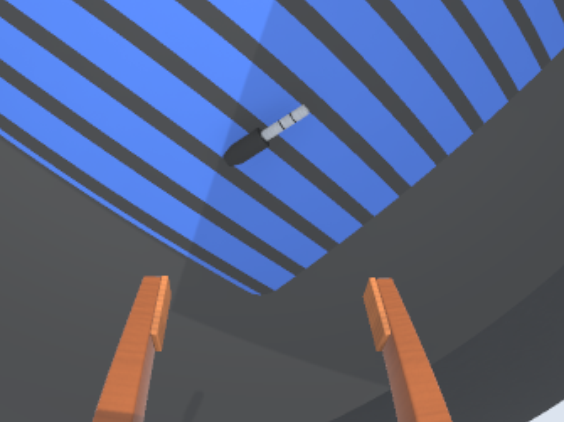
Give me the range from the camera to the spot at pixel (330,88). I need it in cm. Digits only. 21.9
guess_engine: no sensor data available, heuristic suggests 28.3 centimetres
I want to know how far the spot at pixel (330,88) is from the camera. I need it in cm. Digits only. 21.9
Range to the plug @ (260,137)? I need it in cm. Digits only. 22.1
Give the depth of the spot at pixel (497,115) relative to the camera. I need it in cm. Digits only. 24.1
